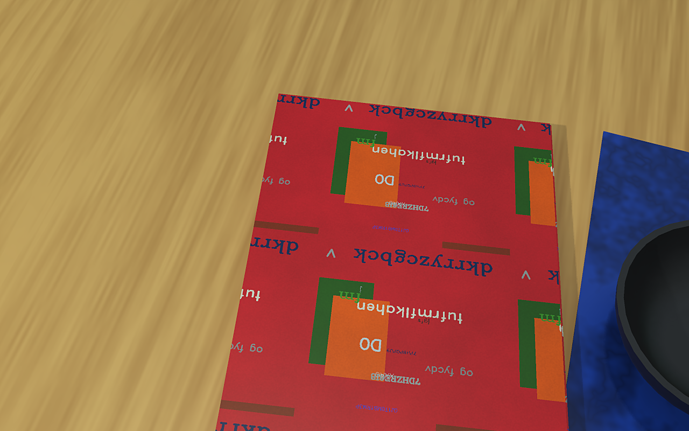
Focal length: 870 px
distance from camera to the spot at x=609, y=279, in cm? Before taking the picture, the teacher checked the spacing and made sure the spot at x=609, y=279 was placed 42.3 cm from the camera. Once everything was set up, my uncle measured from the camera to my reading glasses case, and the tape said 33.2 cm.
42.3 cm
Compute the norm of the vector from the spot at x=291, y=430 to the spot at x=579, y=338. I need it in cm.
14.2 cm
